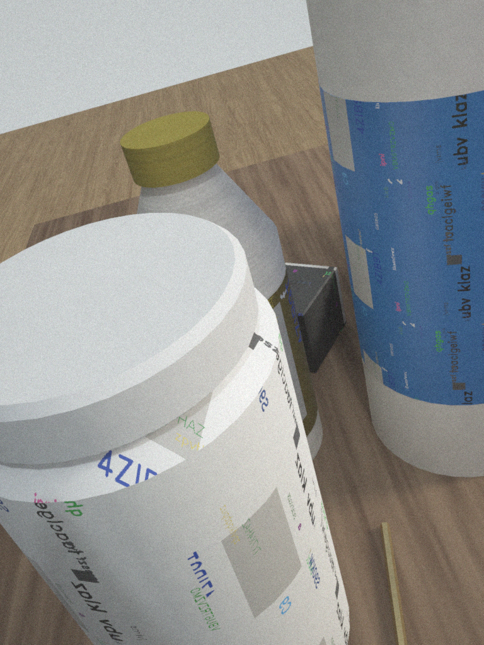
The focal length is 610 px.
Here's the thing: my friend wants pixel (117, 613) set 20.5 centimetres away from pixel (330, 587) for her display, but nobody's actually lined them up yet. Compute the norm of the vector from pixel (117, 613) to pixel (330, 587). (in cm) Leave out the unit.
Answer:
6.6
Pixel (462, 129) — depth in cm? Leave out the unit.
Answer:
15.8
